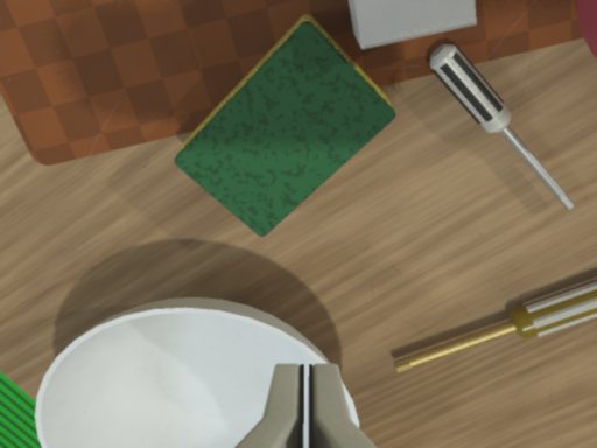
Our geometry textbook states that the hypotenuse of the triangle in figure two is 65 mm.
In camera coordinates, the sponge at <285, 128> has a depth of 269 mm.
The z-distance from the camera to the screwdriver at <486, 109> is 278 mm.
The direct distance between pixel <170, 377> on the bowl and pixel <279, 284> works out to 101 mm.
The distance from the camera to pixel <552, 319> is 328 mm.
